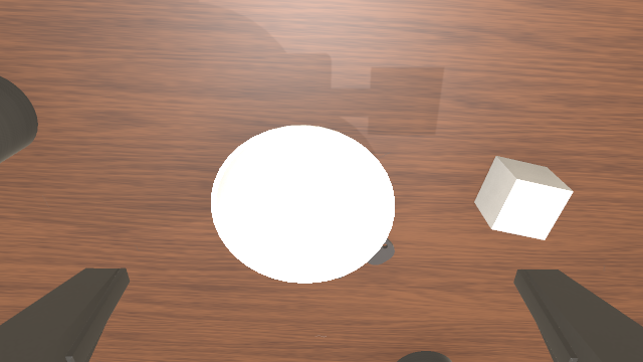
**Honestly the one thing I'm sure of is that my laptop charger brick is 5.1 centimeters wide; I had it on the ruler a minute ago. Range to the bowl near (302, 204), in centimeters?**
27.7 centimeters

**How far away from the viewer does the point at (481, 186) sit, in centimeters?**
27.3 centimeters

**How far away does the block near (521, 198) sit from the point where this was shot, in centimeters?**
23.9 centimeters

